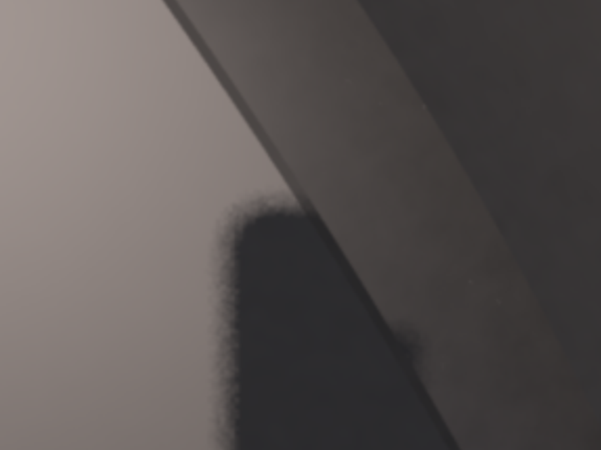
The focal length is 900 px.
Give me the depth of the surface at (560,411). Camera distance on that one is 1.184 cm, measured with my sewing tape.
About 1.184 m, going by the photo. Is 1.184 cm a typo?
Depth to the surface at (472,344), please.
1.149 m
